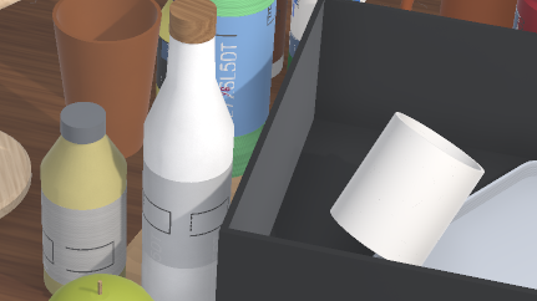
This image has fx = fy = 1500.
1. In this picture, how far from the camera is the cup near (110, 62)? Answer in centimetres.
105.5 cm.
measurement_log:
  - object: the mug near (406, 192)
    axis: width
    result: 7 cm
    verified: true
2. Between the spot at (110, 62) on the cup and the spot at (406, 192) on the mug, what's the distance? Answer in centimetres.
21.3 cm
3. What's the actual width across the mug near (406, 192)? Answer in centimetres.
7 cm
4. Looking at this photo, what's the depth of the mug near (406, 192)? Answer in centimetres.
97.7 cm.
